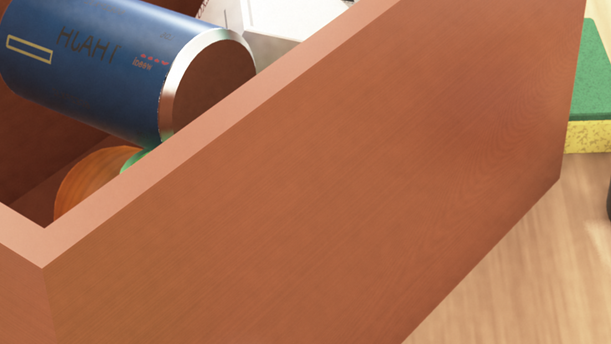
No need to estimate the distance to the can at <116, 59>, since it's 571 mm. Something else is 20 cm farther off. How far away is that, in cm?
77.1 cm.
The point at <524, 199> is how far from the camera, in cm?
72.5 cm.
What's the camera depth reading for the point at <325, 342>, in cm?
58.3 cm.
